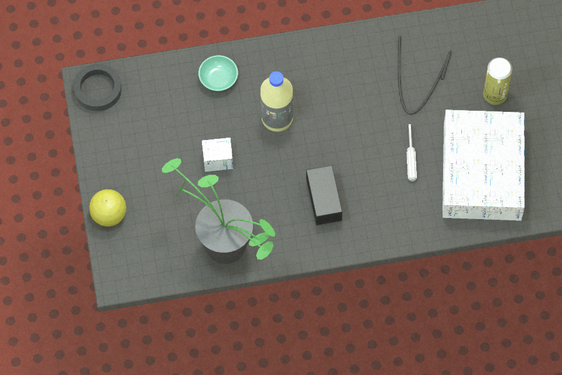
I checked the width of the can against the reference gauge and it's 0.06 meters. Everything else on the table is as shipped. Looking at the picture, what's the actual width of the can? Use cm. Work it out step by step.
Physical span = 6.0 cm (given)
Answer: 6.0 cm
